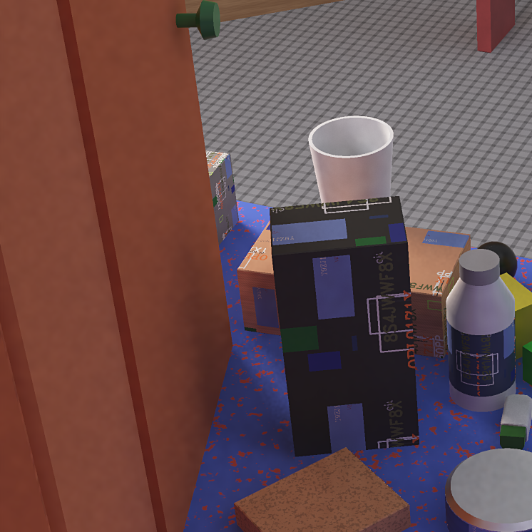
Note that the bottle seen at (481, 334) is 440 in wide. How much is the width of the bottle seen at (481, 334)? That 440 in doesn't fit this picture. I'd estimate 2 in.
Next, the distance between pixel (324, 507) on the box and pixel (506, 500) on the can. 5 in
